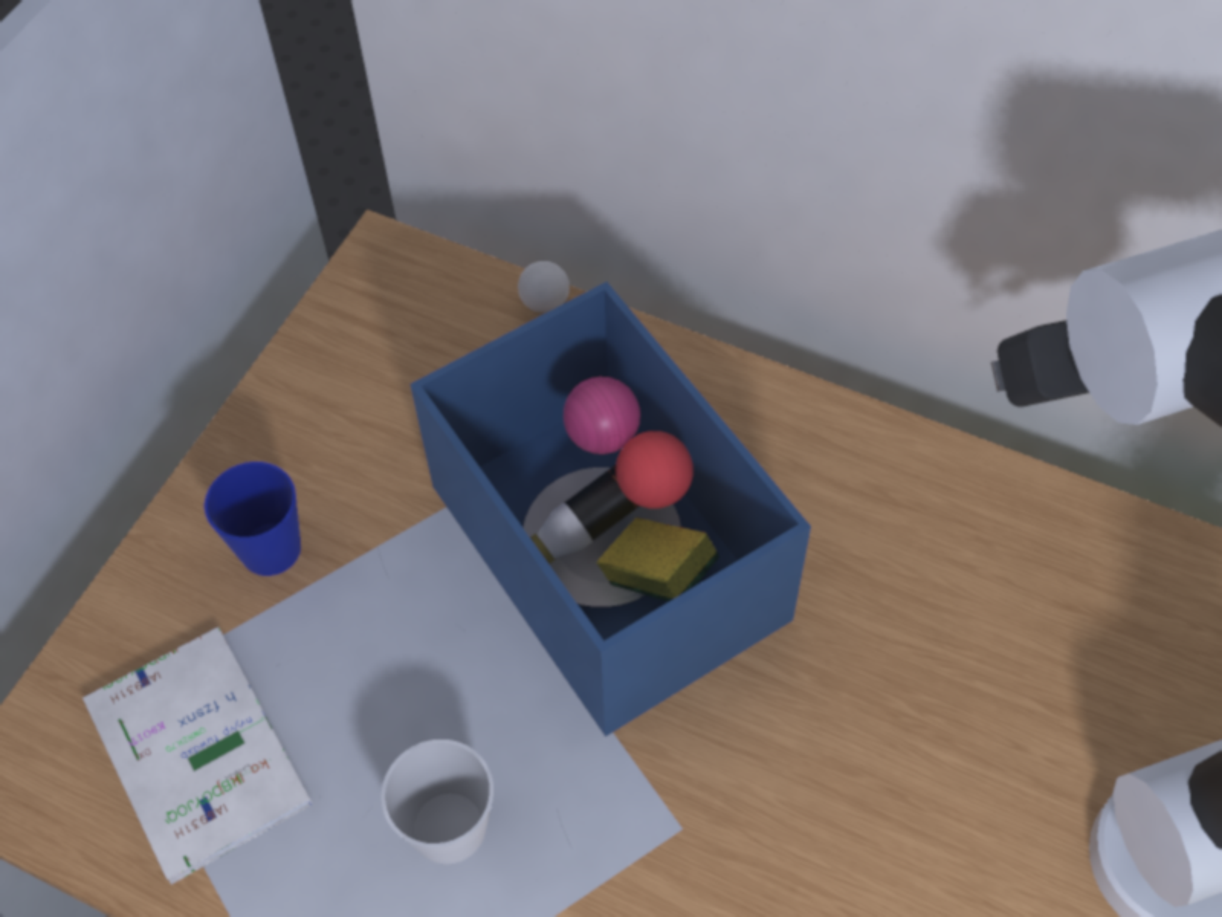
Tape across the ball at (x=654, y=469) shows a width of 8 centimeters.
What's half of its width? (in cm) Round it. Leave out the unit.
4
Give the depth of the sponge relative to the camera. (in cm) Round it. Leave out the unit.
165
